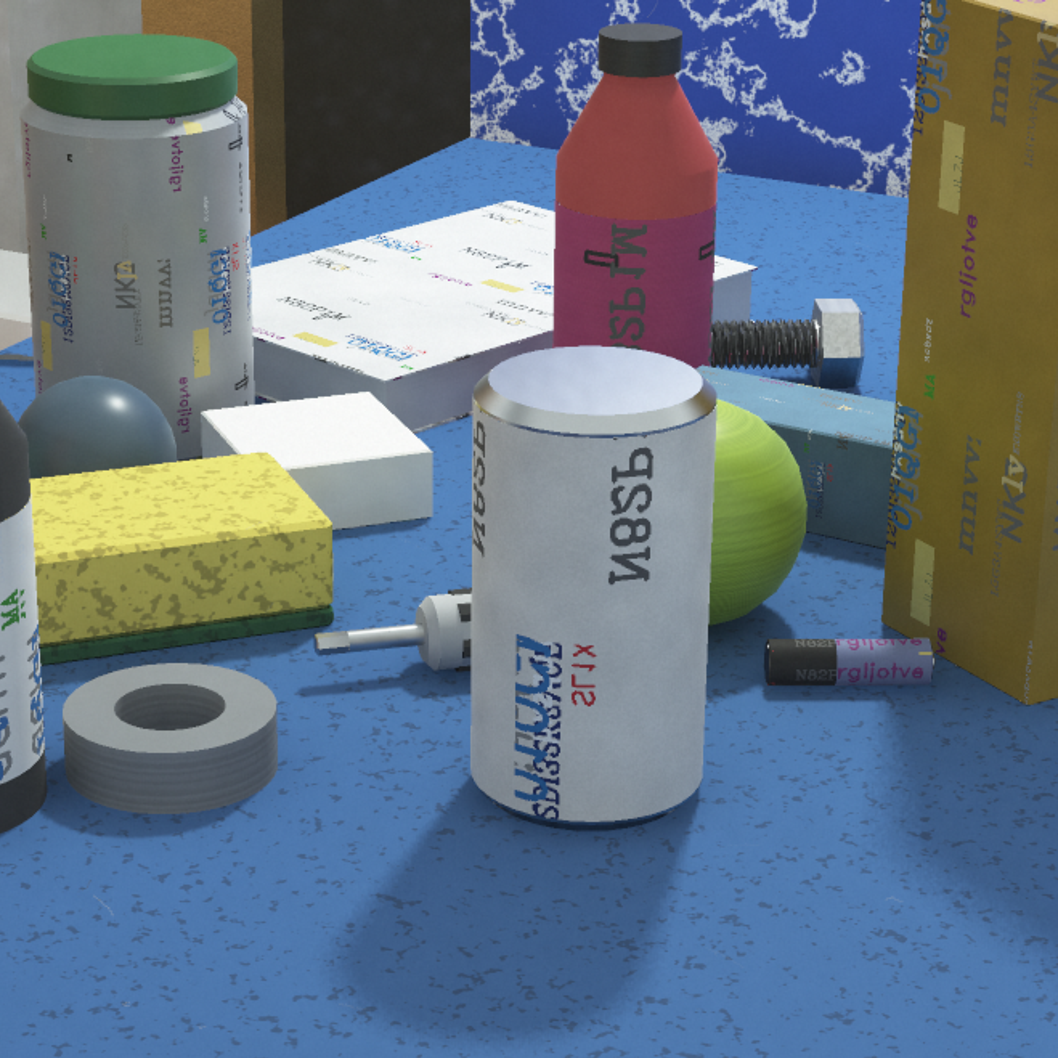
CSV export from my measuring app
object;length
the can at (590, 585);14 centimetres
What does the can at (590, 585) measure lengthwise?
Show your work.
Real size ≈ 14.0 cm, as given
There's nothing to calculate: the length is 14.0 cm.
